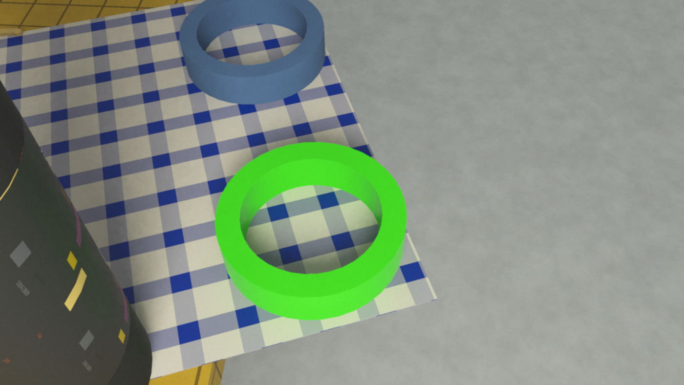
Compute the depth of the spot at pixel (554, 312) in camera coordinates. About 52.4 inches.
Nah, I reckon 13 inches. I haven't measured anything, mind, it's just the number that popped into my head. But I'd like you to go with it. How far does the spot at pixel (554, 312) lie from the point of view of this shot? About 52.4 inches.
